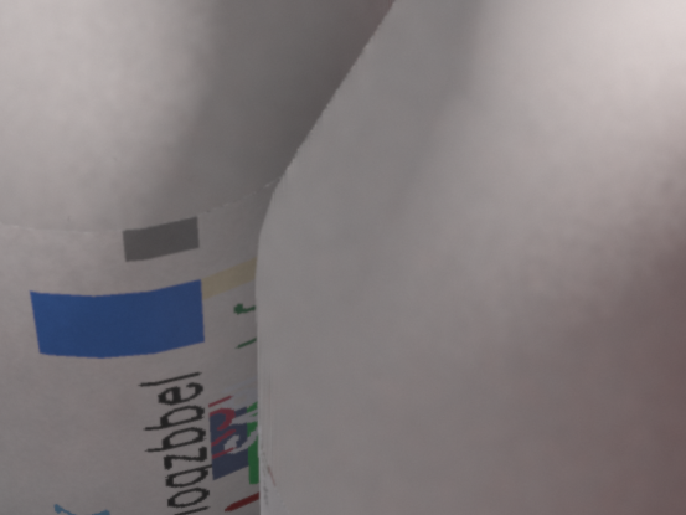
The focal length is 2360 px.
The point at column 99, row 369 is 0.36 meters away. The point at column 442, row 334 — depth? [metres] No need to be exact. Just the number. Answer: 0.27
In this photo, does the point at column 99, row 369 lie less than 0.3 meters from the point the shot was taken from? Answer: no
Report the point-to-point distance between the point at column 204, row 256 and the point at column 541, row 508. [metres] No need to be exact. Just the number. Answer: 0.09
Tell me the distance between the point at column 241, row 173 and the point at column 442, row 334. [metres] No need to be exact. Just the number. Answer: 0.07
